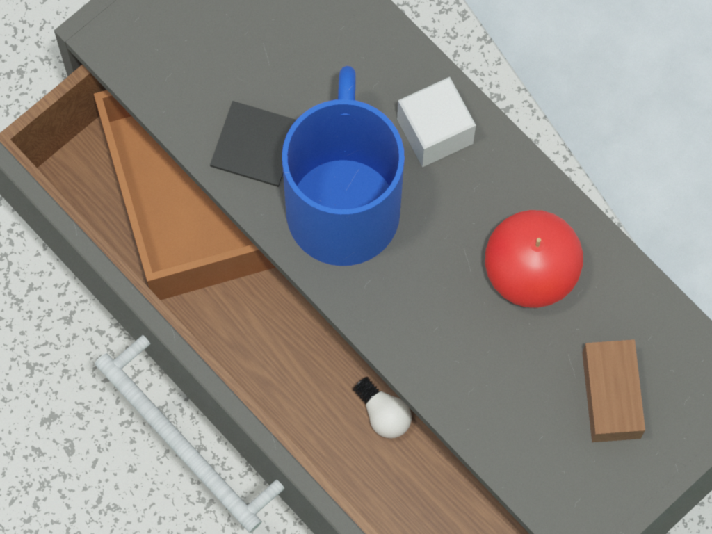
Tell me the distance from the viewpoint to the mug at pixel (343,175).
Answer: The mug at pixel (343,175) has a depth from the camera of 149 centimetres.
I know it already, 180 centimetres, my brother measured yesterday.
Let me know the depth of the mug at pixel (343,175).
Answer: The mug at pixel (343,175) has a depth from the camera of 180 centimetres.
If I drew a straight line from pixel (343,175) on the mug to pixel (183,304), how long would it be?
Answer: Straight-line distance, pixel (343,175) on the mug to pixel (183,304): 20 centimetres.
